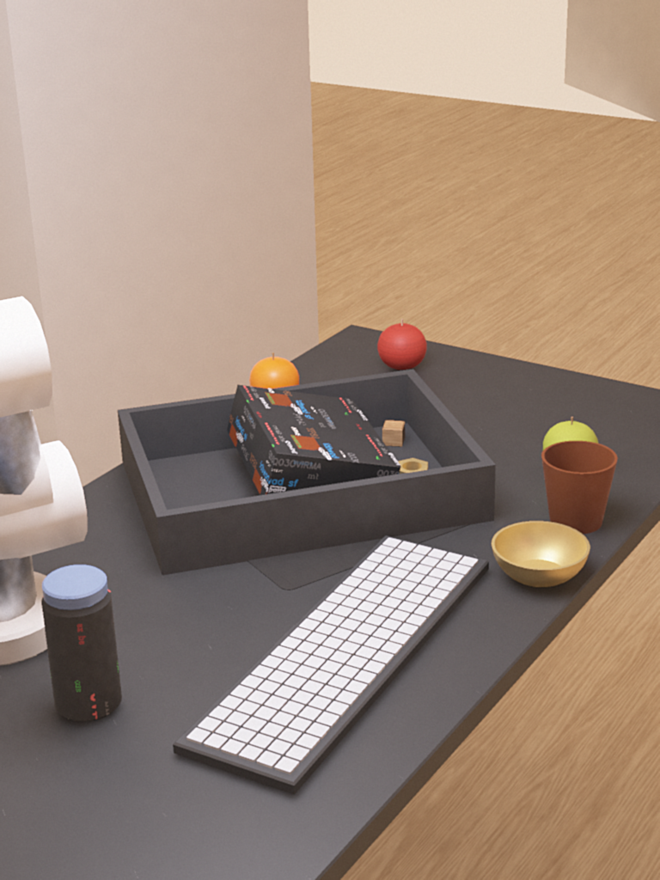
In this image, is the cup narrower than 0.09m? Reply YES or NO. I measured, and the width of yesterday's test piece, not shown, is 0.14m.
YES
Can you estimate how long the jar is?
The longest visible dimension of the jar is 0.15m.
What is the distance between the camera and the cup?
Seen from the camera, the cup lies at a depth of 1.69m.
